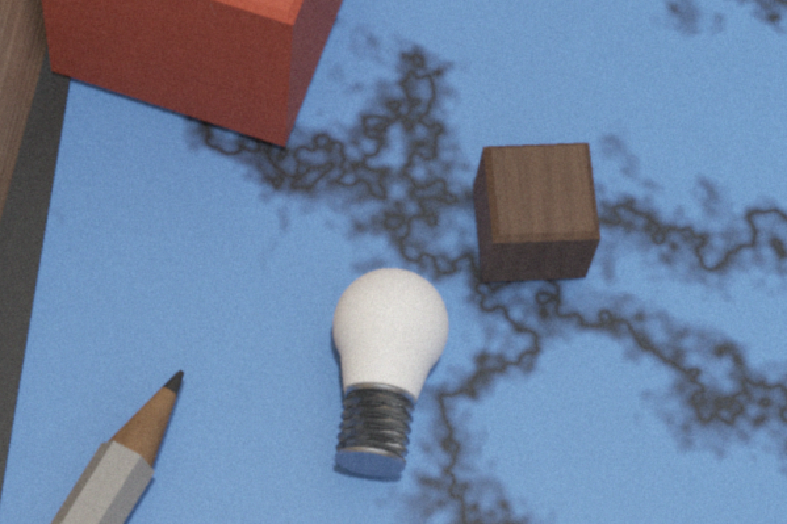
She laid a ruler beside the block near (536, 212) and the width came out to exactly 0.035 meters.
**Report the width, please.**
0.035 meters.

